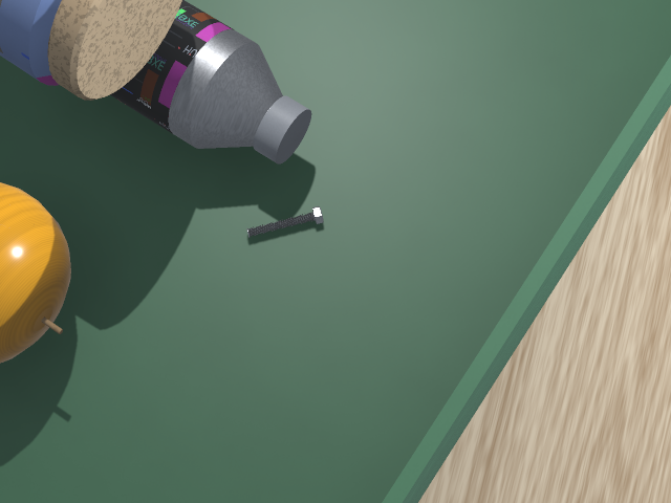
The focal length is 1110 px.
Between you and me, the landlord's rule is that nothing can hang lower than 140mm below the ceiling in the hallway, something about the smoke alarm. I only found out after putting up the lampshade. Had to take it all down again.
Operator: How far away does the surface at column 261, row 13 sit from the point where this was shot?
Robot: 586mm
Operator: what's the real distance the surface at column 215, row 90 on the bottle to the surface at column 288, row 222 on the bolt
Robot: 74mm
